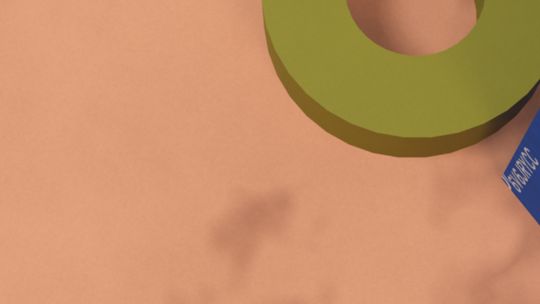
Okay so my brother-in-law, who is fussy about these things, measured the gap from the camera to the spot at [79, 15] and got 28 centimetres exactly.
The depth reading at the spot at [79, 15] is 28 centimetres.
